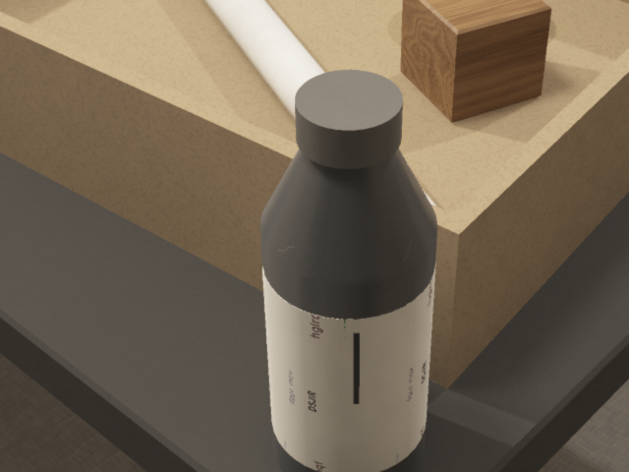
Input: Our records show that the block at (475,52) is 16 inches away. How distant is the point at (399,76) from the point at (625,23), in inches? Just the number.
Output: 3.8
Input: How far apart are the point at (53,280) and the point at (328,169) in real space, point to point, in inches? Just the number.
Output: 5.8
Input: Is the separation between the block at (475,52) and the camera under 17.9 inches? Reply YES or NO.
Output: YES
